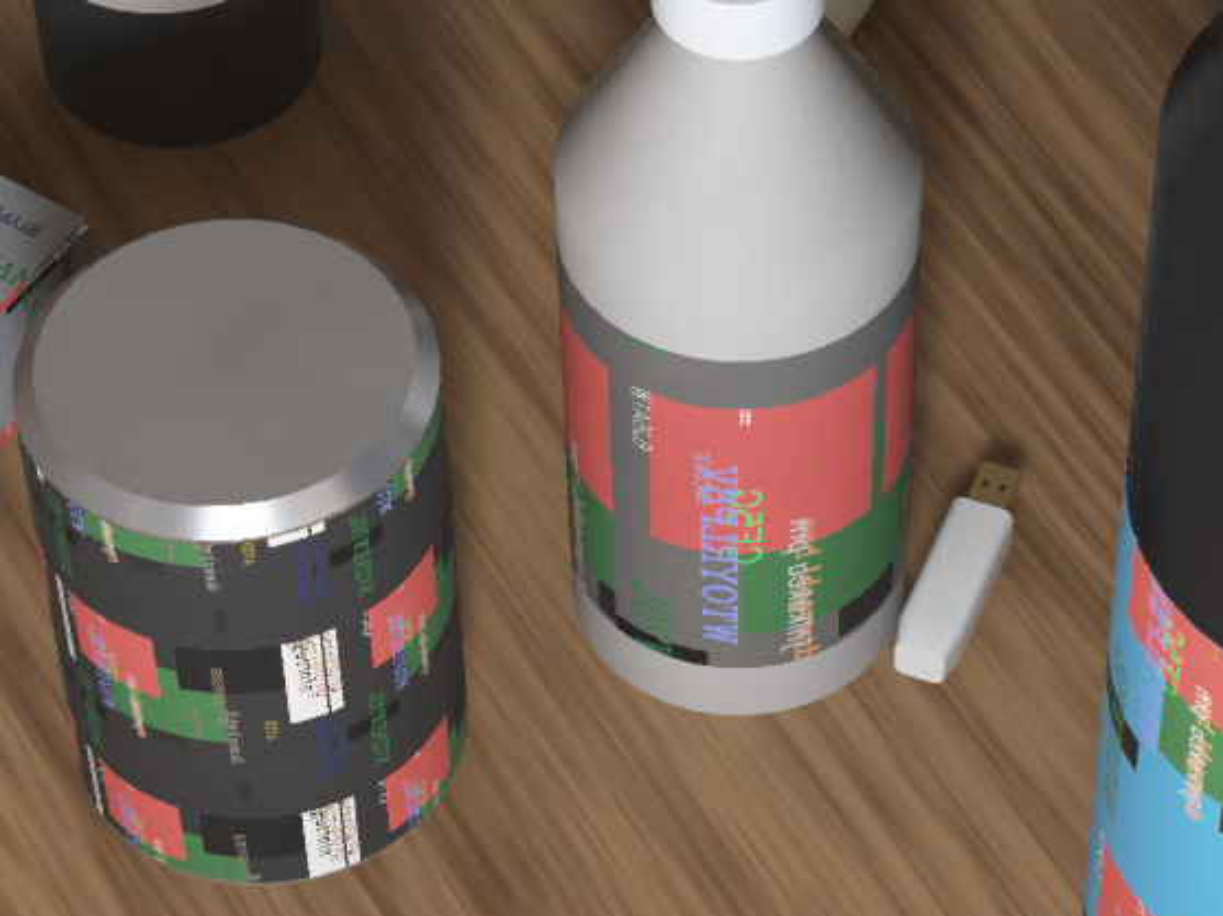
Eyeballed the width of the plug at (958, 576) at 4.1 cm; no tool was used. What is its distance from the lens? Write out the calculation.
Actual span ~ 1.4 cm
Edge pixels: (926, 556), (990, 585)
Apparent span = sqrt((990 - 926)**2 + (585 - 556)**2) = 70 px
Focal length ~ 4760 px
Distance = focal length * actual span / apparent span = 4760 * 1.4 / 70 = 95.2 cm
